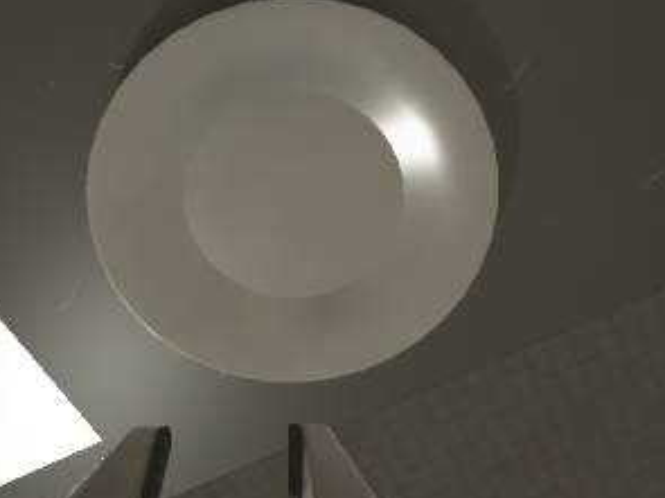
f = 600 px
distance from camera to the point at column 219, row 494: 1530 millimetres
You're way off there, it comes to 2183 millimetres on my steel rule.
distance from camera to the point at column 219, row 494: 2183 millimetres
